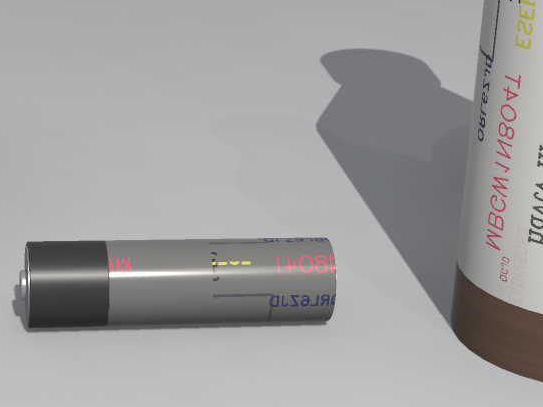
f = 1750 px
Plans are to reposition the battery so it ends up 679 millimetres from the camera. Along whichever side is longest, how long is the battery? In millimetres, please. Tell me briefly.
66 millimeters end to end.

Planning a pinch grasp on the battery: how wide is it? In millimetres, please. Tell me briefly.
Maybe 18 millimeters.

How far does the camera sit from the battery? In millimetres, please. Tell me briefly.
That's 365 millimeters.

